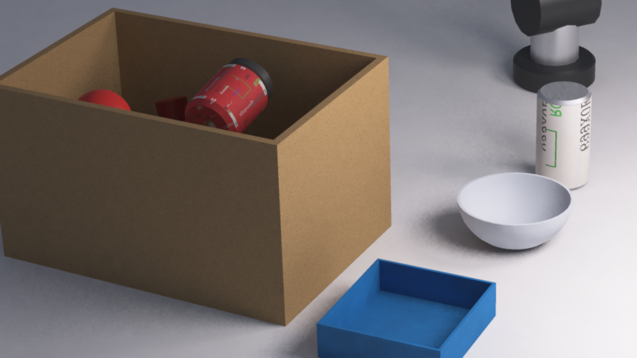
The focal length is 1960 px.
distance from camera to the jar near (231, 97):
222 centimeters.
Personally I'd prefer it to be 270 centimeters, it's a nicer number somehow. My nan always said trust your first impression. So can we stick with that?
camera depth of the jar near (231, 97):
222 centimeters.
